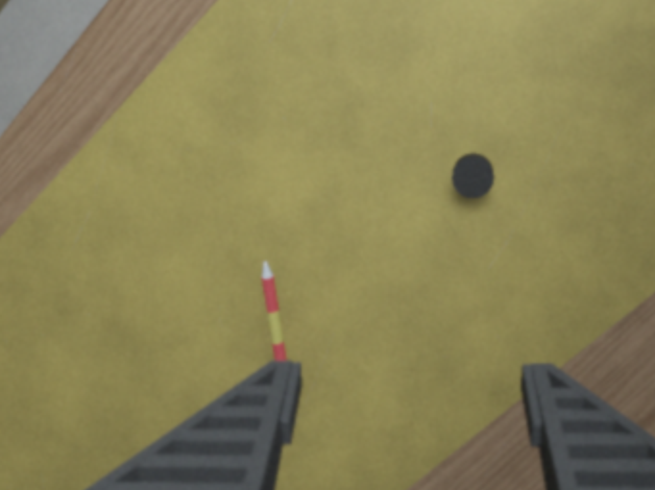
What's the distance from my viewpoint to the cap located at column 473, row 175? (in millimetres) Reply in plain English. The cap located at column 473, row 175 has a depth from the camera of 452 millimetres.
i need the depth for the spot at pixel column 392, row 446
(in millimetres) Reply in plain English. In camera coordinates, the spot at pixel column 392, row 446 has a depth of 524 millimetres.
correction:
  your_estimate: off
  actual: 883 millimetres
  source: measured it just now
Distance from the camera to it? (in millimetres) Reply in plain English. The depth of the spot at pixel column 392, row 446 is 883 millimetres.
